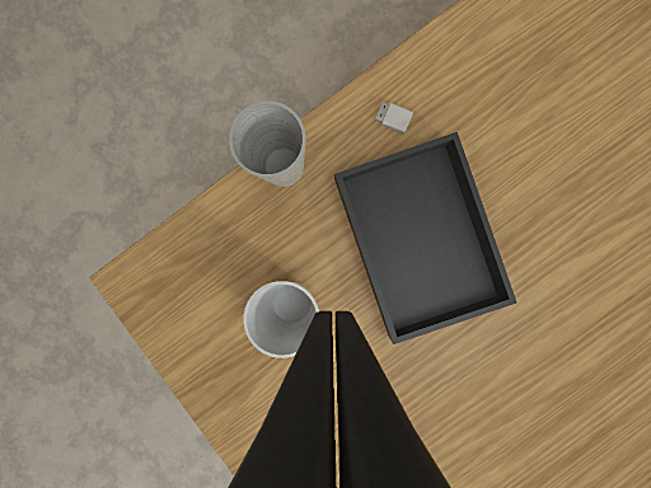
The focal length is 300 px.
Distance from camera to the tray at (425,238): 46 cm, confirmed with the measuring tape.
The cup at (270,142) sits 43 cm from the camera.
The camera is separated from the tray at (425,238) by 46 cm.
